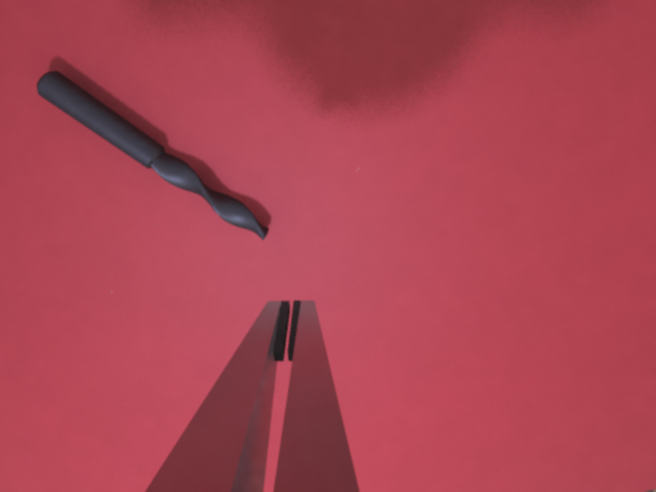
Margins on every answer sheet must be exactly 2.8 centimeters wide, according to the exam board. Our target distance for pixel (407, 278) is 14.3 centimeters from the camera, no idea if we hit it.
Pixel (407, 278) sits 18.5 centimeters from the camera.
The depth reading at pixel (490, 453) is 27.9 centimeters.
